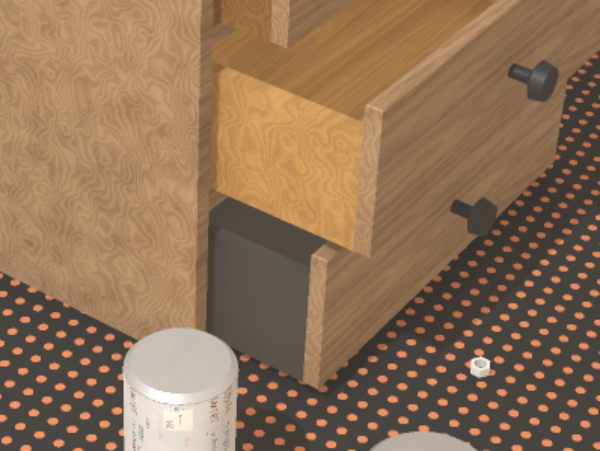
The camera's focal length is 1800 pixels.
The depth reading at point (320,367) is 116.9 cm.
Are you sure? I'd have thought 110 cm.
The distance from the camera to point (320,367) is 116.9 cm.
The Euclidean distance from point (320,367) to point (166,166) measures 16.6 cm.
